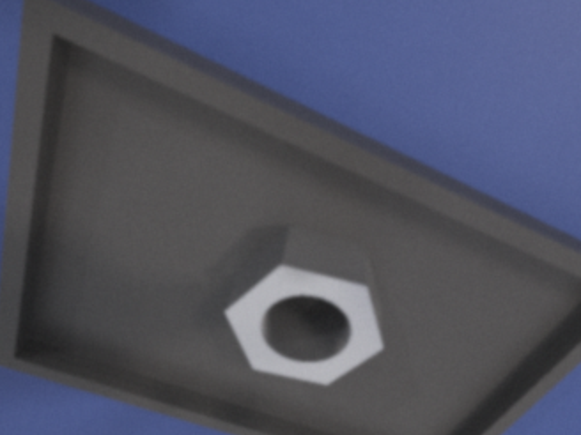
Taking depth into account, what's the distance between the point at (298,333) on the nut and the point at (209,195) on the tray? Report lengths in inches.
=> Straight line: 1.9 inches.
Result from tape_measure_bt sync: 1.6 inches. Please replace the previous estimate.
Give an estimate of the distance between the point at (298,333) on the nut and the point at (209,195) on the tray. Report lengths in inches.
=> Straight line: 1.6 inches.
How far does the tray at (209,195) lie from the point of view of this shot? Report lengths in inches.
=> 4.3 inches.
